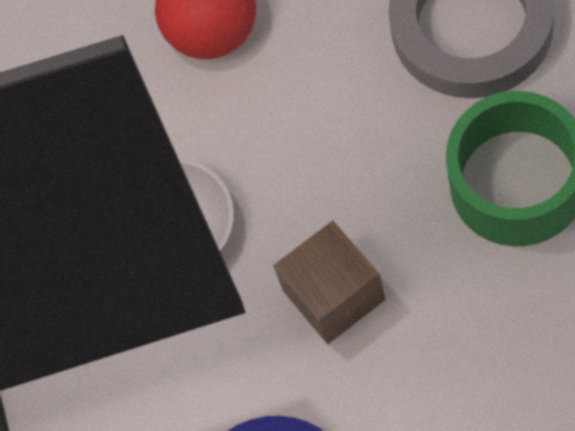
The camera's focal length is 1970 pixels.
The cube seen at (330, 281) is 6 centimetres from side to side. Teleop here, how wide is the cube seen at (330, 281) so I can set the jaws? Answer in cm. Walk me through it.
True size = 6.0 cm, as given
Answer: 6.0 cm
